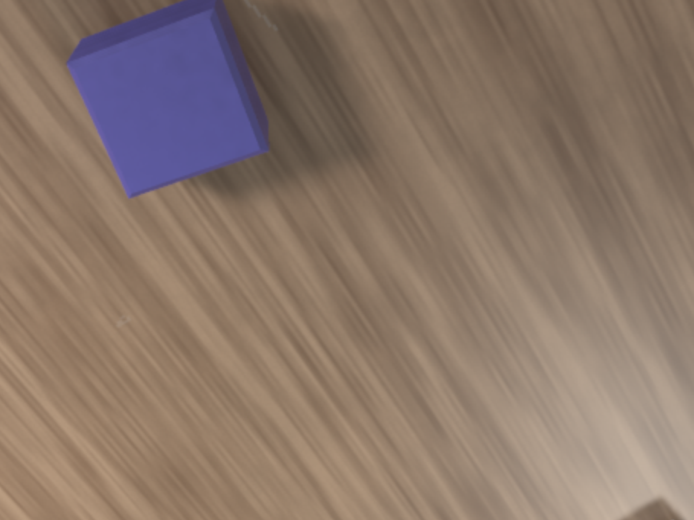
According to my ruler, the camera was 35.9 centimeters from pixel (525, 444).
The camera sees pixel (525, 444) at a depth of 35.9 centimeters.
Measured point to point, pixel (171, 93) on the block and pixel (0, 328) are 11.6 centimeters apart.
